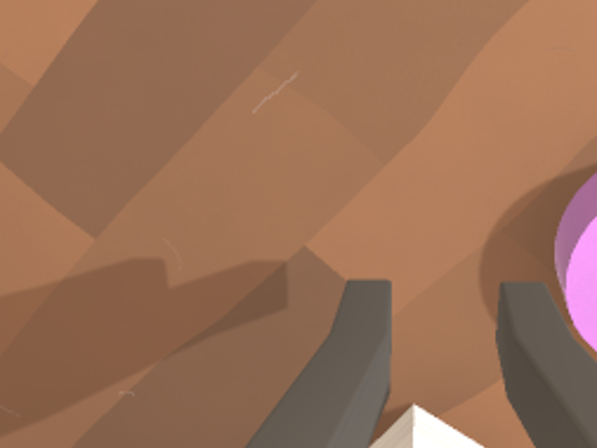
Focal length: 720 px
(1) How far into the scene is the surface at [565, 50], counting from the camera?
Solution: About 18.1 cm.
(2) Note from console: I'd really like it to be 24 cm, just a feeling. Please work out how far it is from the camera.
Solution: About 18.1 cm.
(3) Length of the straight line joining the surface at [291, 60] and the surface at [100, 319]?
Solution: About 10.9 cm.
